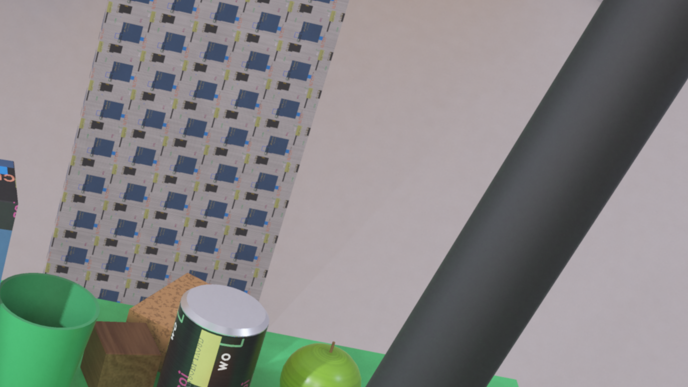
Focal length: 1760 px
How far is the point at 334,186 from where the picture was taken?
about 3.865 m

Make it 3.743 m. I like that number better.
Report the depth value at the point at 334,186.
about 3.865 m

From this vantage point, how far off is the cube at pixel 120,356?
about 1.44 m

